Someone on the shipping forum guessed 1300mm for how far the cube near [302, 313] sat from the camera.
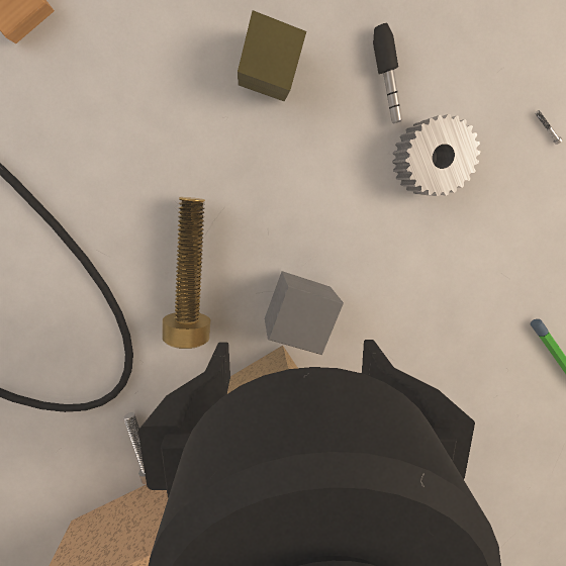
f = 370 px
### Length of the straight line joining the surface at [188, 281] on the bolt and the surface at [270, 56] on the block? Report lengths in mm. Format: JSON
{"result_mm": 132}

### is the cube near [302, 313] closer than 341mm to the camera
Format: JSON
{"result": true}

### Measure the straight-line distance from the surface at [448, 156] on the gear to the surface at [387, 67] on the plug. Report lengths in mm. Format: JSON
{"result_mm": 65}

